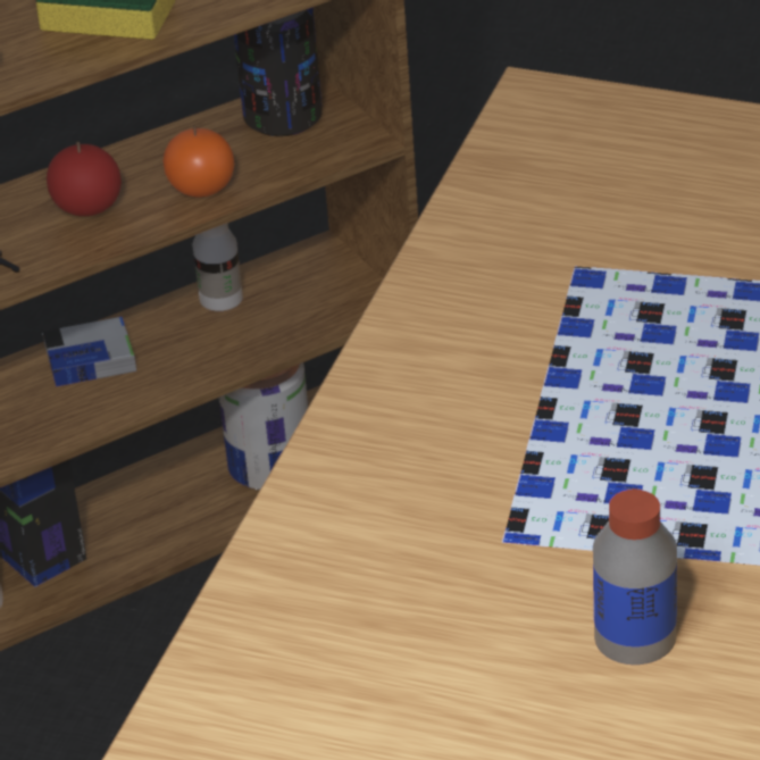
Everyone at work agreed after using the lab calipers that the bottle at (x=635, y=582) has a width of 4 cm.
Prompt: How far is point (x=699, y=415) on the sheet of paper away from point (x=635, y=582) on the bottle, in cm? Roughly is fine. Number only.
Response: 21

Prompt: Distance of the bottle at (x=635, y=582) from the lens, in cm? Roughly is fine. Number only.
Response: 136

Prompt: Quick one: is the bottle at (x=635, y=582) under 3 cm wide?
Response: No.

